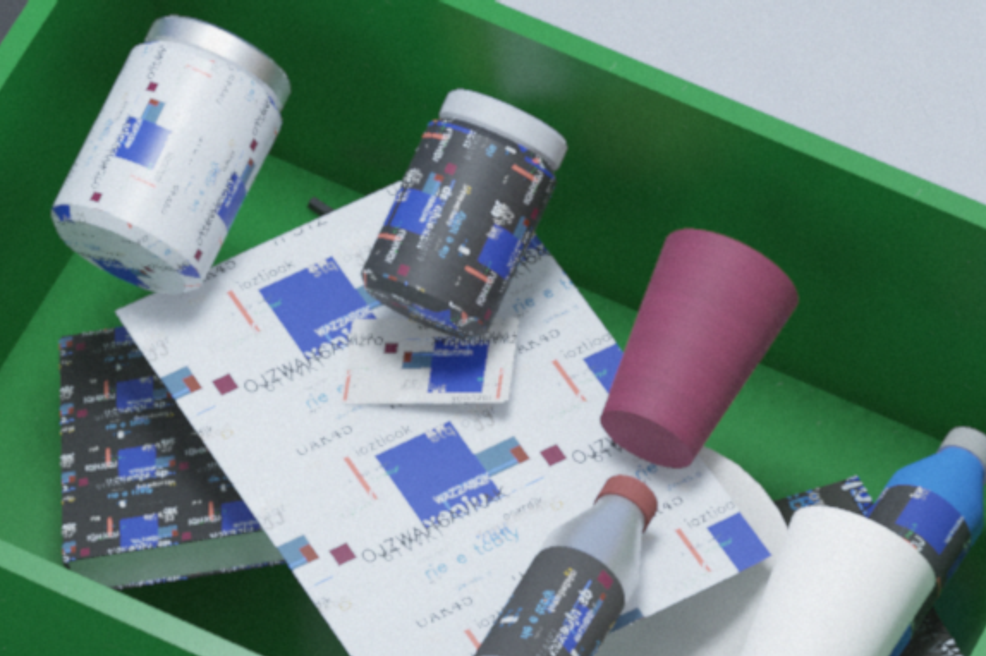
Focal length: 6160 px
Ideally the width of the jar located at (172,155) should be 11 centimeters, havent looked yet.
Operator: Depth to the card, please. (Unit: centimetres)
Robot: approx. 311 centimeters
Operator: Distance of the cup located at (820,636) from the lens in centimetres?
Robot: approx. 297 centimeters
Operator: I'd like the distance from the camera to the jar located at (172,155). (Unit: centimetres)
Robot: approx. 308 centimeters
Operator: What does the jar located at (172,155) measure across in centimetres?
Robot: approx. 8 centimeters
